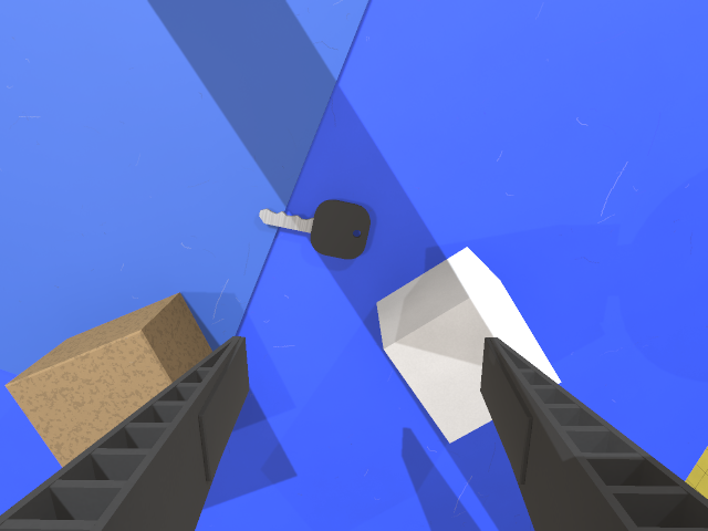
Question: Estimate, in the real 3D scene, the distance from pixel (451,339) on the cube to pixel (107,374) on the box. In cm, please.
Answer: 14.4

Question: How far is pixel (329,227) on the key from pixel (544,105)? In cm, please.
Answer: 11.4

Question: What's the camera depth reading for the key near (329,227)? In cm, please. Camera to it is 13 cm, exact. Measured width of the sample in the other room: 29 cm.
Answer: 13

